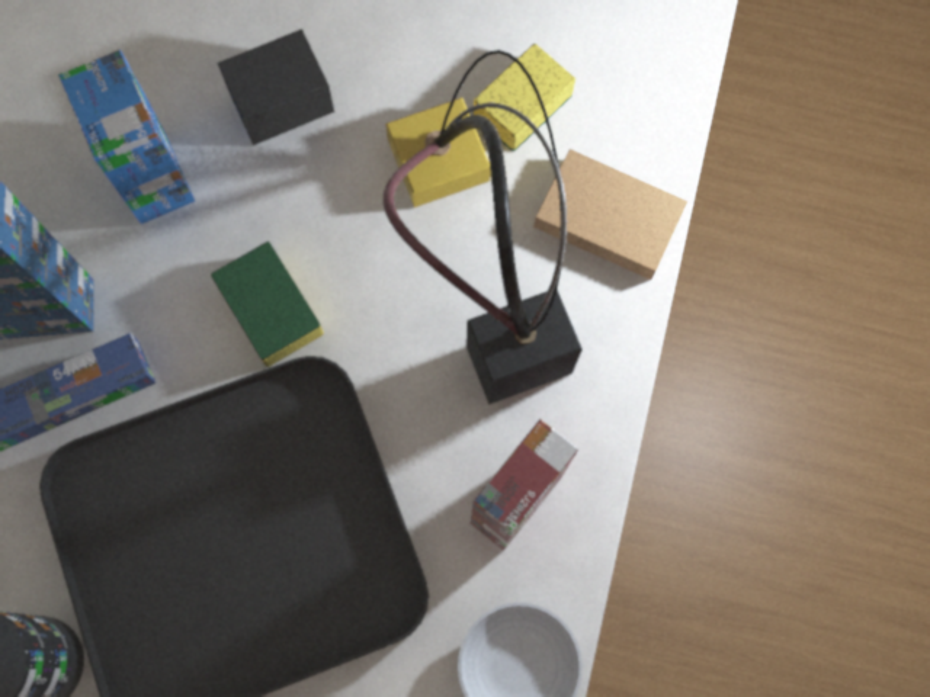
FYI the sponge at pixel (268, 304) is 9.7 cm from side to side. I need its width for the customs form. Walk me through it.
Real size = 9.7 cm (from the question)
Answer: 9.7 cm
